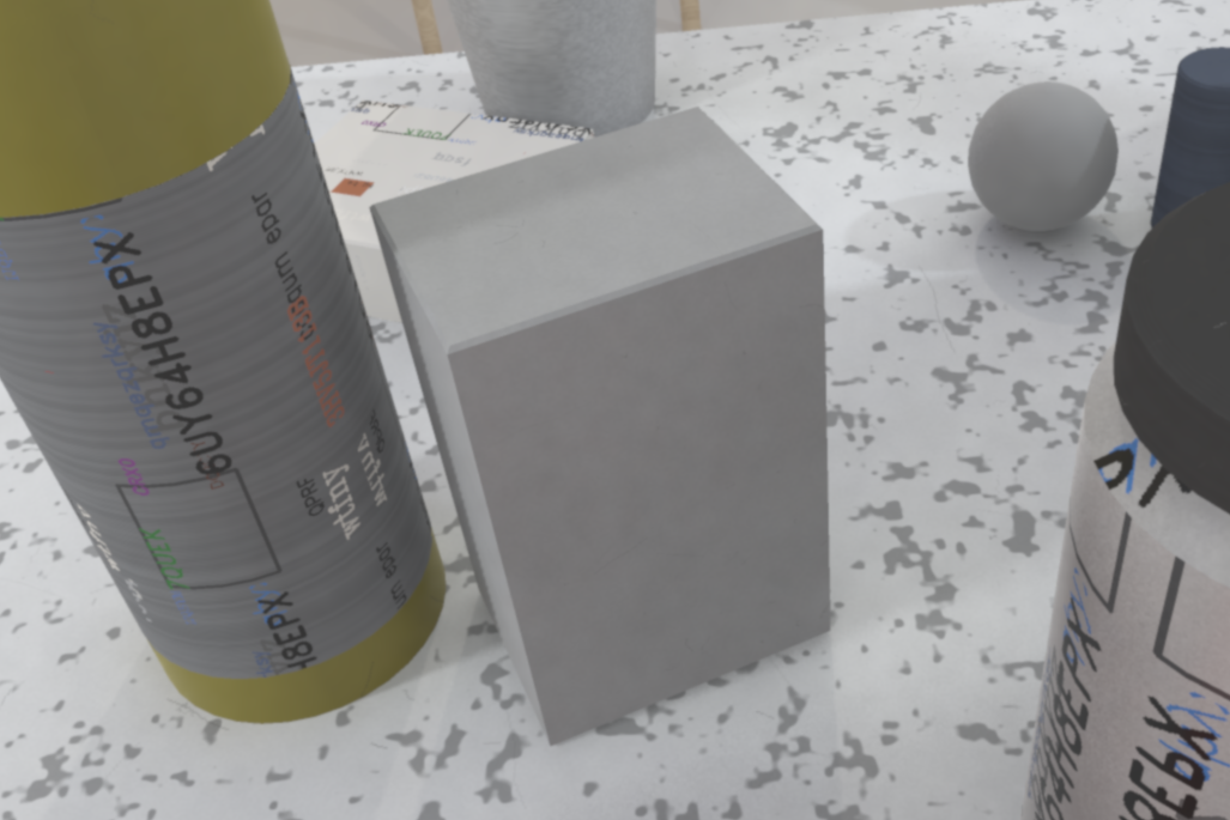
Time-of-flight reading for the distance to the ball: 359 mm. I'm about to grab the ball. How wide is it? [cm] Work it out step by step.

Distance = 35.9 cm (as stated)
Edge pixels: (988, 210), (1097, 102)
Apparent span = sqrt((1097 - 988)**2 + (210 - 102)**2) = 153 px
Focal length ~ 1340 px
True span = distance * apparent span / focal length = 35.9 * 153 / 1340 = 4.1 cm
